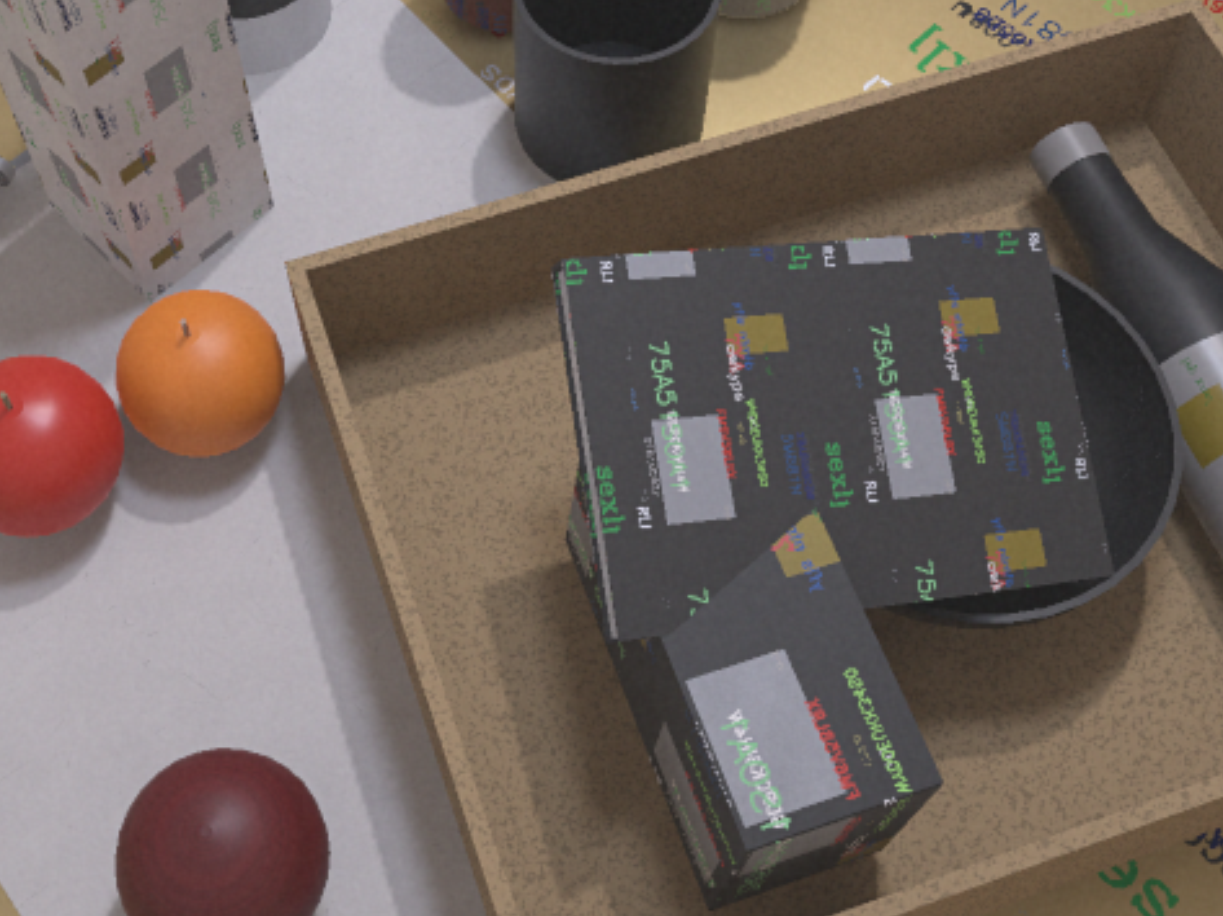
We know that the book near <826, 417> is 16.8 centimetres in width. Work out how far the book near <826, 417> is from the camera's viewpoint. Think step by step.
Physical size = 16.8 cm (given)
Opposite edges: (809, 245), (856, 596)
Size in the image = √((856 − 809)² + (596 − 245)²) = 354 px
Focal length ≈ 1750 px
Depth = focal length × physical size / size in the image = 1750 × 16.8 / 354 = 83.1 cm
